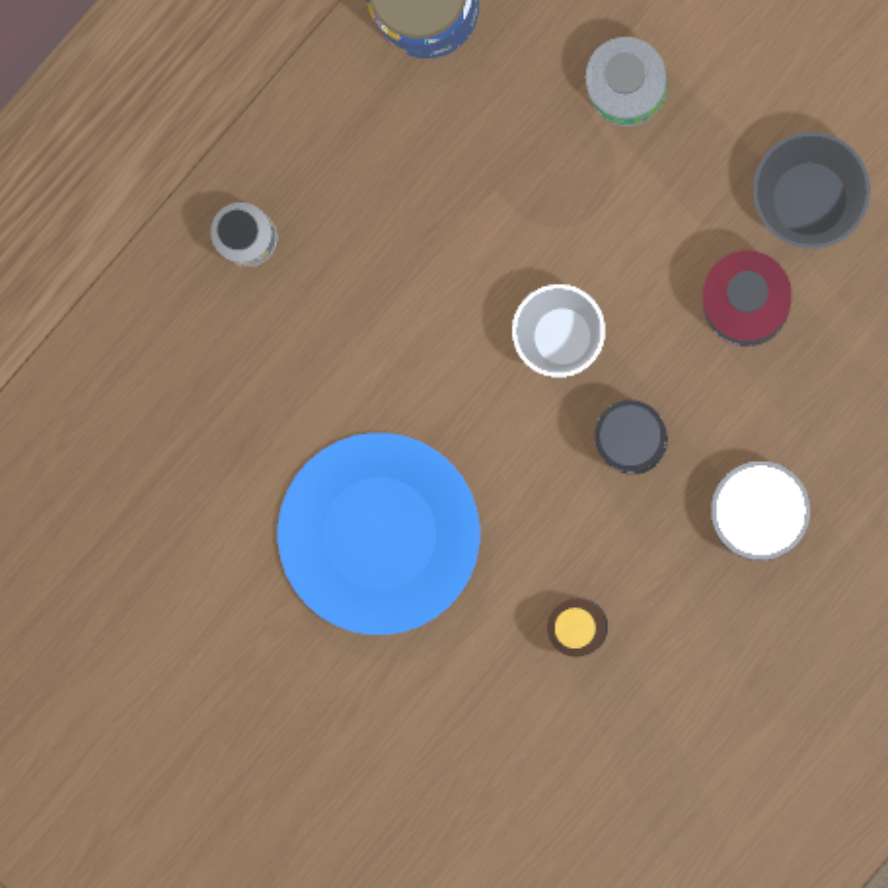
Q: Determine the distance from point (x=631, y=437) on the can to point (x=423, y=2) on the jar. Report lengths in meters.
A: roughly 0.36 m
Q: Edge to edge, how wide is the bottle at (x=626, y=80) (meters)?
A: My estimate is 0.06 m.
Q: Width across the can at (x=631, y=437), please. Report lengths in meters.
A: Looks like 0.05 m.
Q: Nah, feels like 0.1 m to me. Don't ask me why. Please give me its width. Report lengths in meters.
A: Around 0.05 m across.
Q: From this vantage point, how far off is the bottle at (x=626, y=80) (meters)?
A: The bottle at (x=626, y=80) sits about 4.26 m away.
